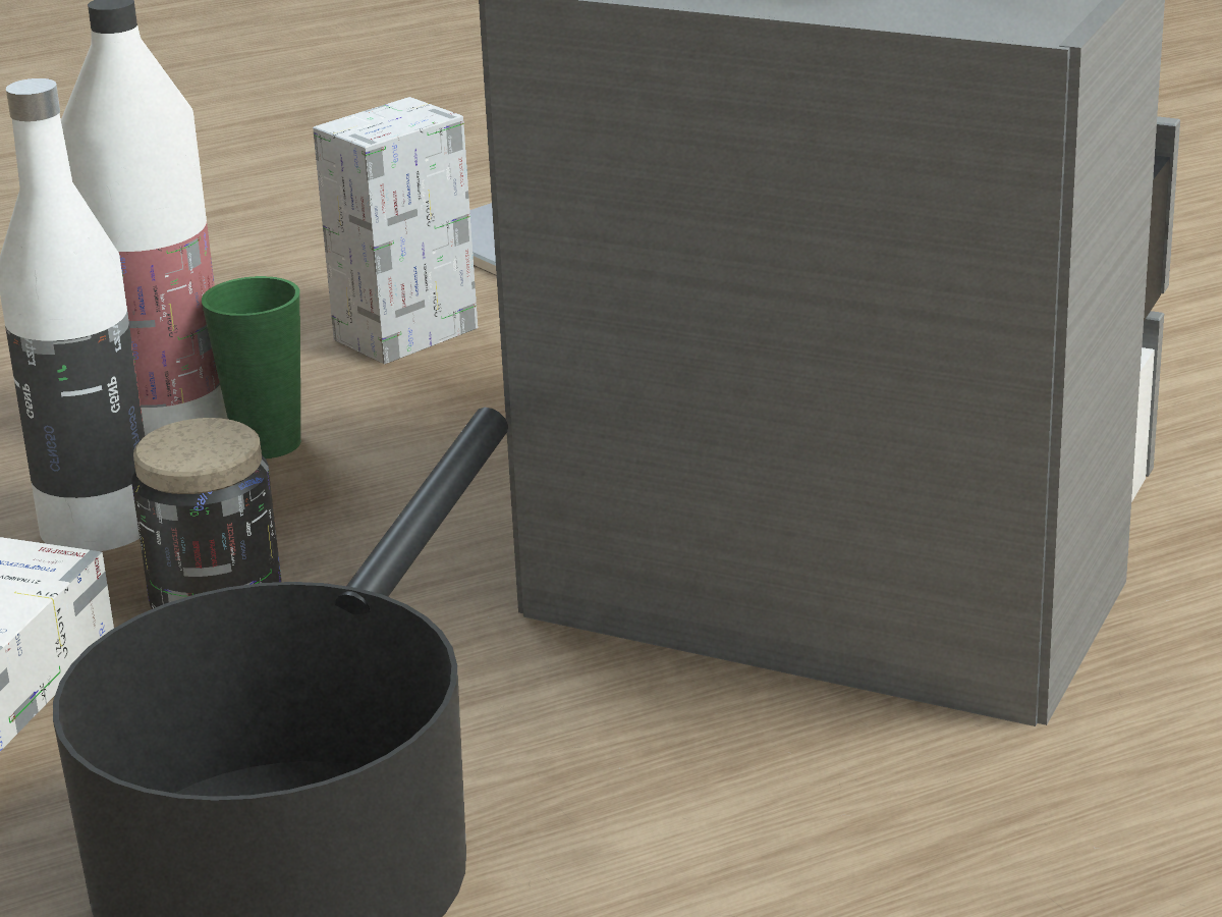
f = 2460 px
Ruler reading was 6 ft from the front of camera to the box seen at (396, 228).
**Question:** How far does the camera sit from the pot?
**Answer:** Approx. 5 ft

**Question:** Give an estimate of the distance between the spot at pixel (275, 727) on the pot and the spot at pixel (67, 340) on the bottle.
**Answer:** Approx. 1 ft

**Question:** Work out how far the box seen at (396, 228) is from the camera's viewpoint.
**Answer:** 6 ft

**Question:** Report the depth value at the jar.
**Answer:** Approx. 5 ft

